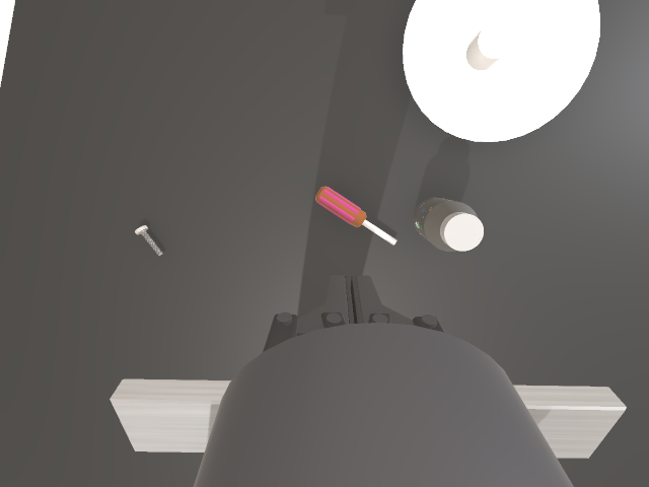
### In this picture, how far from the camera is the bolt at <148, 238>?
37.2 centimetres.

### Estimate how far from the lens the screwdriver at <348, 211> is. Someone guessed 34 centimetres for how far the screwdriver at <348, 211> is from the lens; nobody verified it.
33.2 centimetres.

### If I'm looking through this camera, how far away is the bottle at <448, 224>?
24.7 centimetres.

